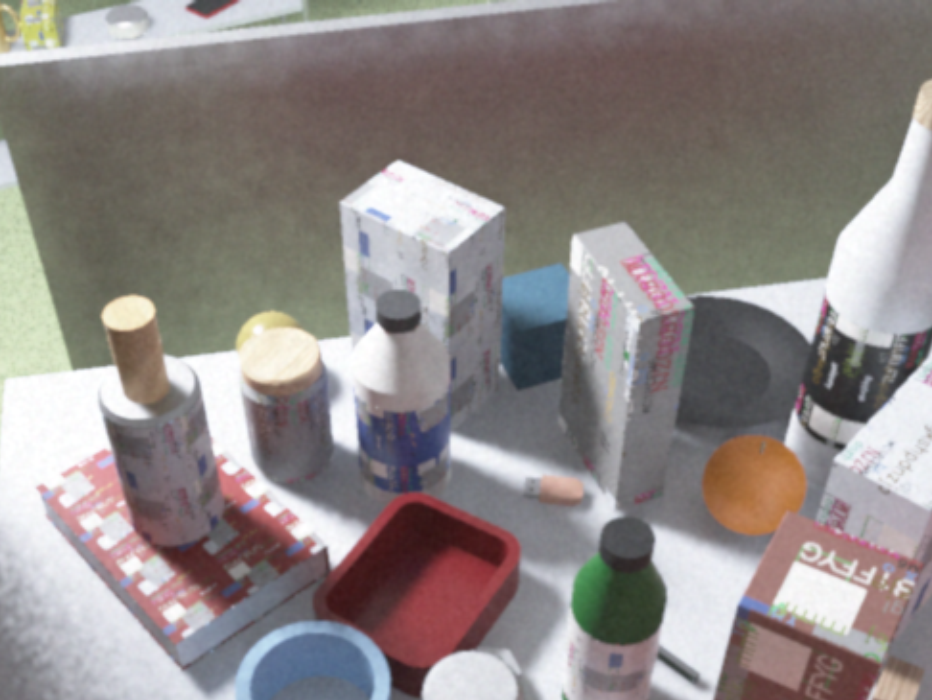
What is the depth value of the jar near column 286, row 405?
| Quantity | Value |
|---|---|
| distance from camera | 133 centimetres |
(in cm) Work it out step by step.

Depth ≈ 133.0 cm, as given
No estimate is needed, so the answer is 133.0 cm.
